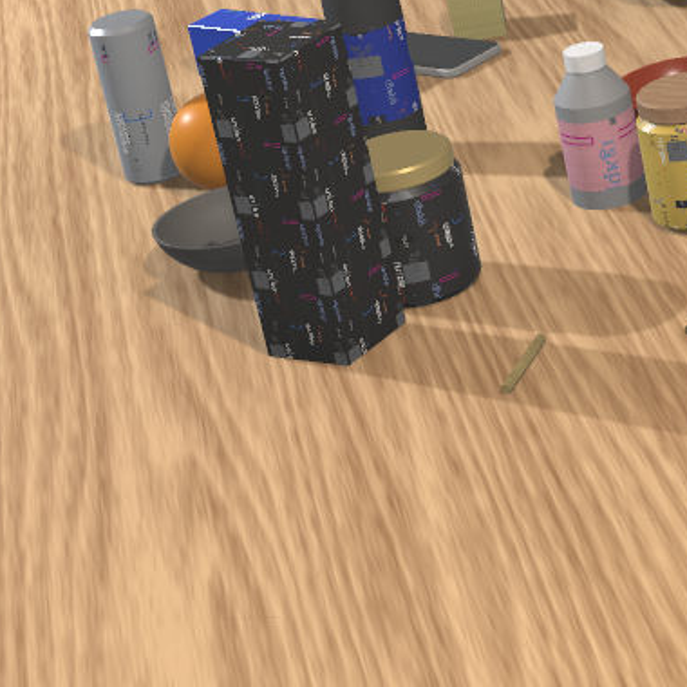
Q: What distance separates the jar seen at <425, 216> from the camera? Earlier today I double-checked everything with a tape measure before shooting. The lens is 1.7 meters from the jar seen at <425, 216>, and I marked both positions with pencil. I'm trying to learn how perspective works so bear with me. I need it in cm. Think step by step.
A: Distance = 170.0 cm (as stated)
No estimate is needed, so the answer is 170.0 cm.
